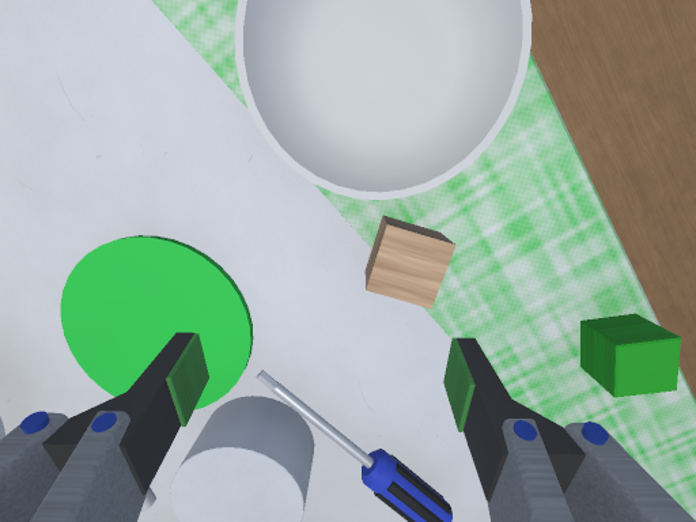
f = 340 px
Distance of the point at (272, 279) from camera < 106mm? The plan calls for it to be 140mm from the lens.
Nope

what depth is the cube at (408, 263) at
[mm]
Close to 129mm.

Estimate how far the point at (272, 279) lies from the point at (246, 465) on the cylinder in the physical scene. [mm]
Somewhere around 82mm.

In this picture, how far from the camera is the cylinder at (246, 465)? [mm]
I'd estimate 148mm.

